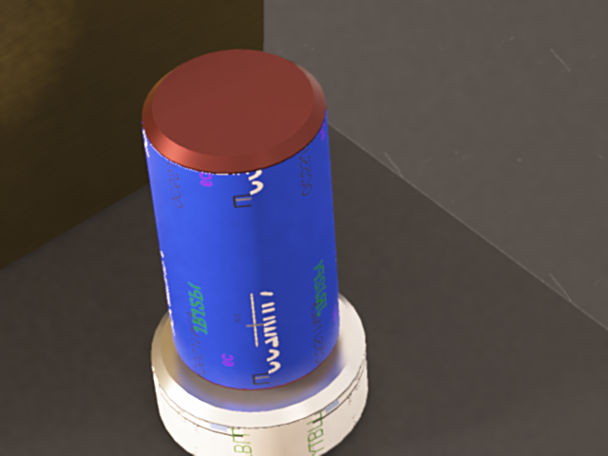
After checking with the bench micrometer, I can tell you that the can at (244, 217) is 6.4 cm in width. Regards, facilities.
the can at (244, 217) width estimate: 6.4 cm.
